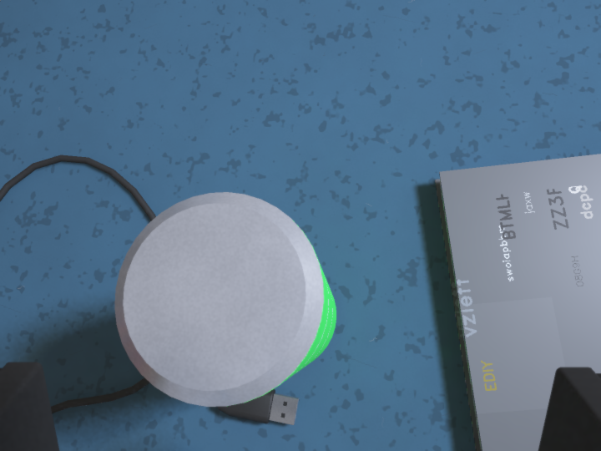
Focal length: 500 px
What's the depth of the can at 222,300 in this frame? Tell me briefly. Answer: I'd estimate 4.8 inches.
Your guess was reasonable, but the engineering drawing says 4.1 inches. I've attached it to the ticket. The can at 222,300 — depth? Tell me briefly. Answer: The depth is 4.1 inches.
